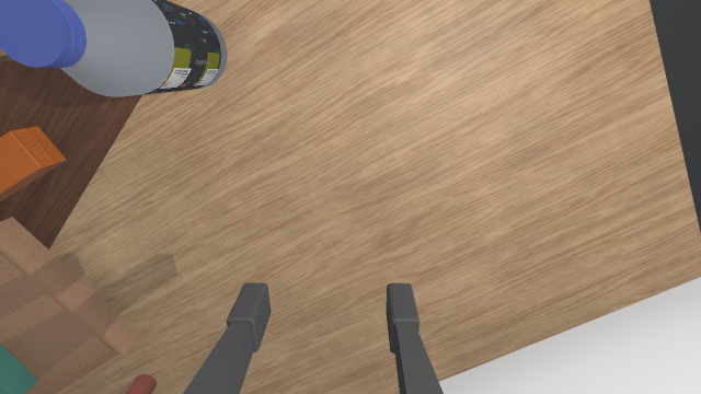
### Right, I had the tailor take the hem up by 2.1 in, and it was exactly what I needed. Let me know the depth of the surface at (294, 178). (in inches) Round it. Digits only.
13

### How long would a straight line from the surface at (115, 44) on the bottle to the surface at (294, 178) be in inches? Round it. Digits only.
7

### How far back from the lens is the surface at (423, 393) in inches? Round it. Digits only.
3

